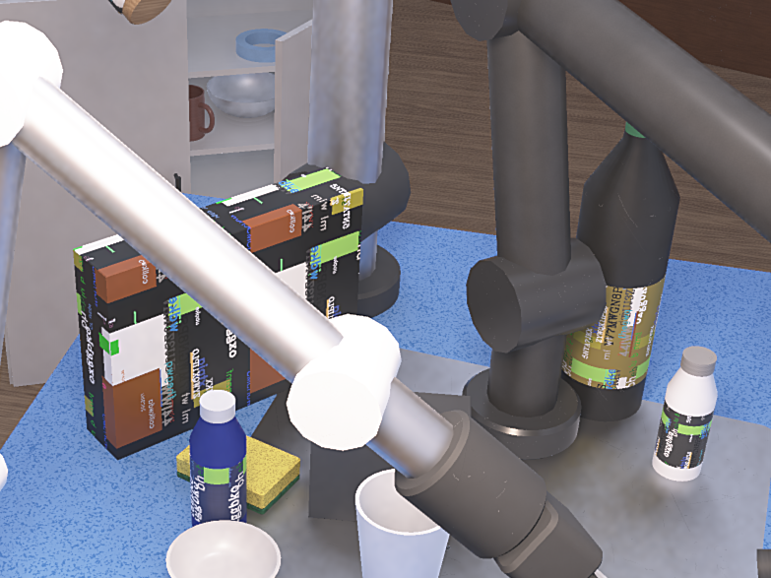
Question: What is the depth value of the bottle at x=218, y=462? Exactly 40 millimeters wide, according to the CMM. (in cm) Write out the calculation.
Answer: Actual size = 4.0 cm (your figure)
Opposite edges: (190, 458), (246, 458)
Size in pixels = 246 - 190 = 56 px
Focal length: about 1410 px
Depth = focal length * actual size / size in pixels = 1410 * 4.0 / 56 = 100.7 cm
